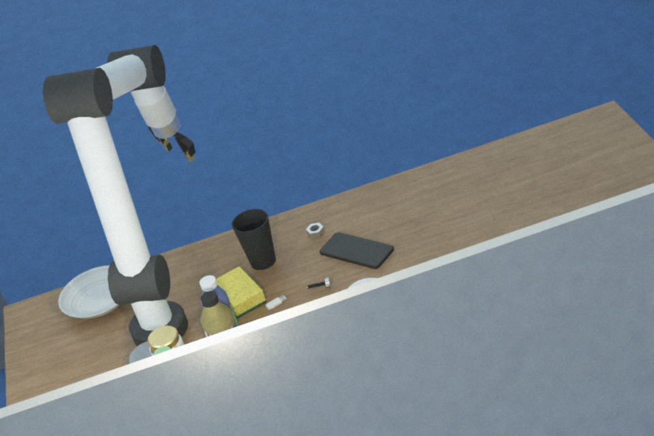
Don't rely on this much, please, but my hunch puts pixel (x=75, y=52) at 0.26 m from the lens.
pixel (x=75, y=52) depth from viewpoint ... 5.07 m
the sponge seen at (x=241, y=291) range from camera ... 2.2 m
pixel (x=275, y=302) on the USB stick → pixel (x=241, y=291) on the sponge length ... 0.07 m
